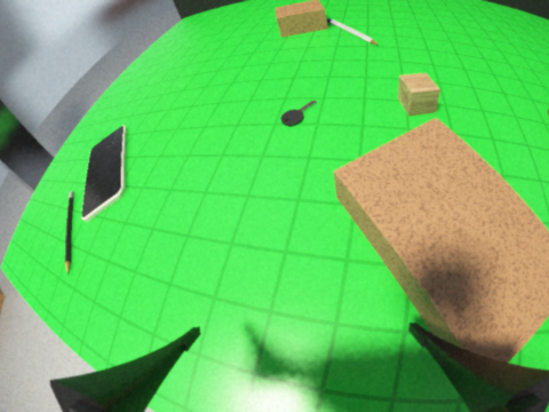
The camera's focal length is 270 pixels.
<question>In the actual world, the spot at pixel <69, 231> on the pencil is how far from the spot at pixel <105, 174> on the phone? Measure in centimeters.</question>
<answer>8.5</answer>
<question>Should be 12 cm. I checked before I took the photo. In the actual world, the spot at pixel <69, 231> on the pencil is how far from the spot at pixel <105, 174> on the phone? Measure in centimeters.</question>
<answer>12</answer>
